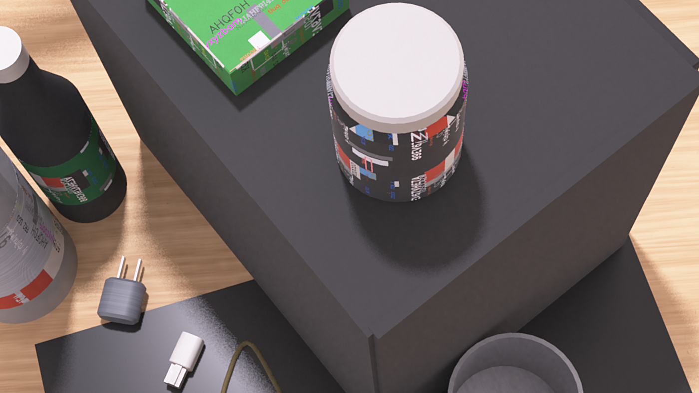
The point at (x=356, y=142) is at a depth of 58.9 cm.
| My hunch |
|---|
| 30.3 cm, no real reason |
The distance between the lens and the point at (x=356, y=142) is 58.9 cm.
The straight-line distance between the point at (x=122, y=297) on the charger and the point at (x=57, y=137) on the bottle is 14.7 cm.
